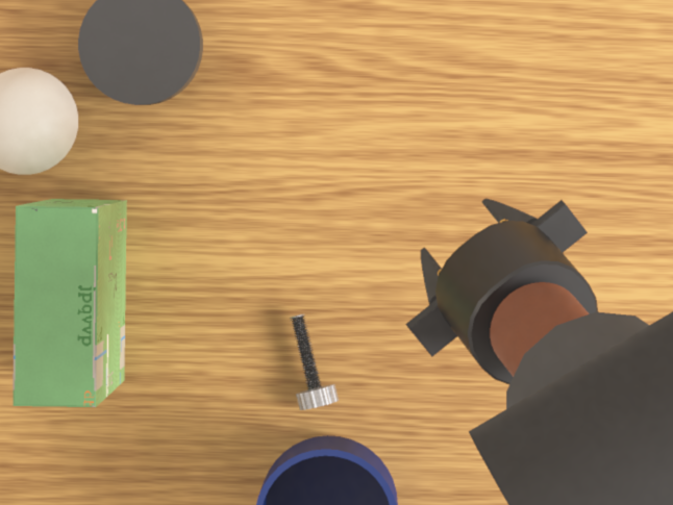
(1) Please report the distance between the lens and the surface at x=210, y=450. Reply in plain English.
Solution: The distance between the lens and the surface at x=210, y=450 is 174 cm.
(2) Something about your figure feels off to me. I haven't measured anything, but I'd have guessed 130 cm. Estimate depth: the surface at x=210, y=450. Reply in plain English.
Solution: The surface at x=210, y=450 has a depth from the camera of 174 cm.
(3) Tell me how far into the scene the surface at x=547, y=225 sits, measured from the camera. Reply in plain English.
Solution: The distance between the lens and the surface at x=547, y=225 is 157 cm.
